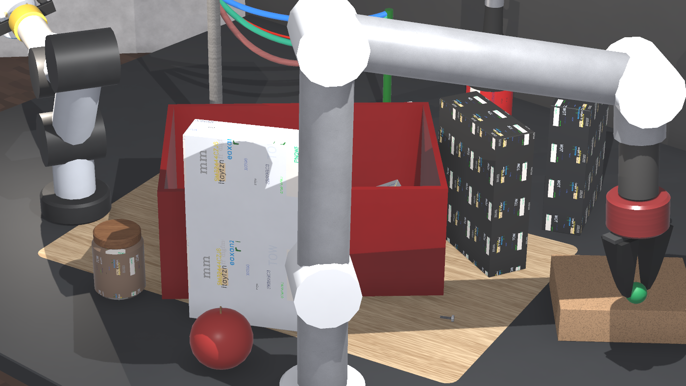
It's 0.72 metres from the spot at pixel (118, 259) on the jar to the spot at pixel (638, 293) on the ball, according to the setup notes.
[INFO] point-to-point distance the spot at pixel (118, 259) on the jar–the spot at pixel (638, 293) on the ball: 0.72 metres
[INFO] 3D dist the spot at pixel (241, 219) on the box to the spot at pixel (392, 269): 0.25 metres
